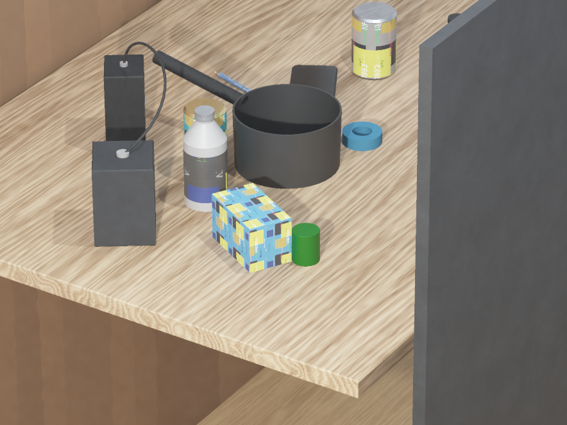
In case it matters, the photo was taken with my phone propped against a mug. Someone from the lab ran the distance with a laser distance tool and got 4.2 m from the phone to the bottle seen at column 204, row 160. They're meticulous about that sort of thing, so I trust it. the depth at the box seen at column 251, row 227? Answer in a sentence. The depth is 4.07 m.
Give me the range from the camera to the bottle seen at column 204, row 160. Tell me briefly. According to the information above, 4.2 m.
